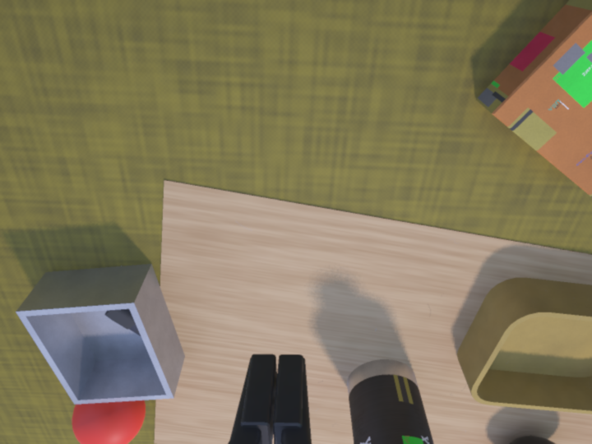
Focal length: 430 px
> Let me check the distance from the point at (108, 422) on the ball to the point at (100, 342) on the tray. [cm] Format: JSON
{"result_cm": 6.1}
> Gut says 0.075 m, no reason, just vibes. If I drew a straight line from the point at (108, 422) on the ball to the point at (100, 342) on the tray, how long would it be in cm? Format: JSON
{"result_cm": 6.1}
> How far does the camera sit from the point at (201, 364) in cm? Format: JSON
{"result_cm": 36.3}
